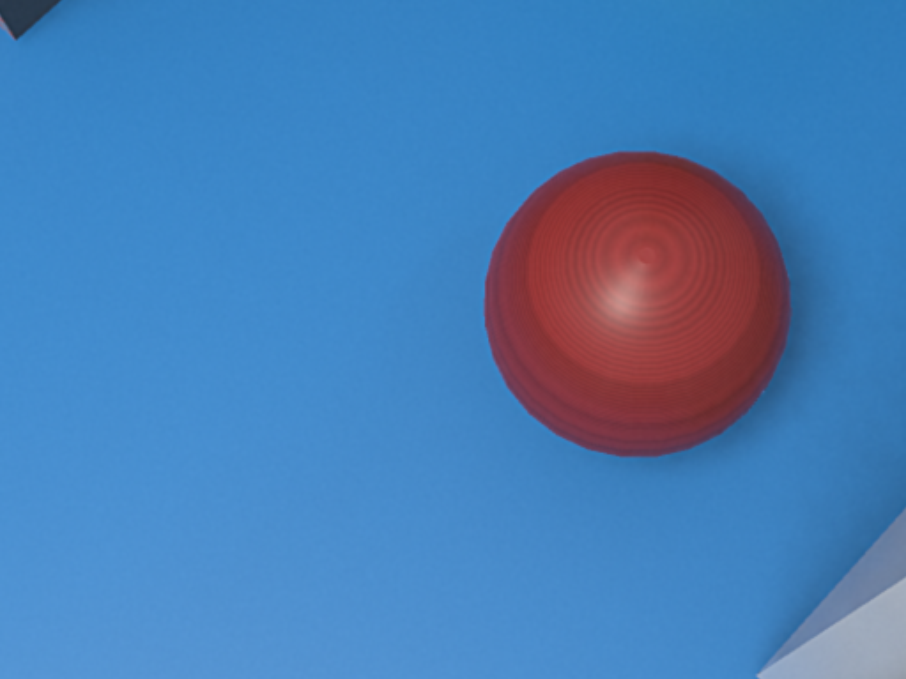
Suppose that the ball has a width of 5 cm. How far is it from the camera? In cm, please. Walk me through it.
Physical span = 5.0 cm (given)
Endpoints: (485, 304), (790, 304)
Apparent span = 790 - 485 = 305 px
Focal length ≈ 1720 px
Depth = focal length · physical span / apparent span = 1720 · 5.0 / 305 = 28.2 cm
